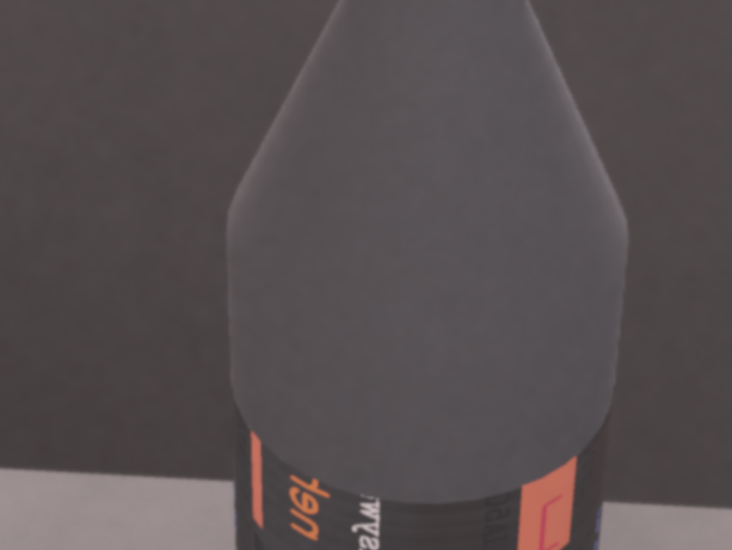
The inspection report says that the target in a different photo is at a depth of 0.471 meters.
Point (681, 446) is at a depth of 1.049 meters.
